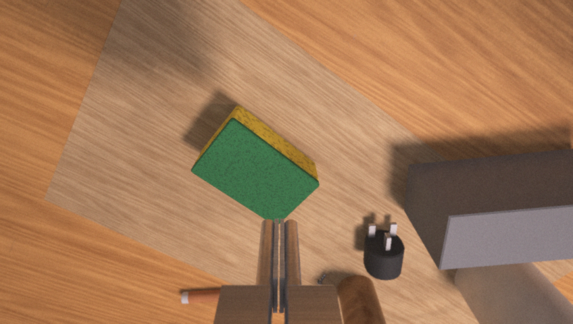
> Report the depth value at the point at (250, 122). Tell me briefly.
Looks like 23.7 cm.
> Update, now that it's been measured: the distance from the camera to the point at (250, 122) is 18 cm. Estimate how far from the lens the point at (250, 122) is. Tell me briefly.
18 cm, as you mentioned.
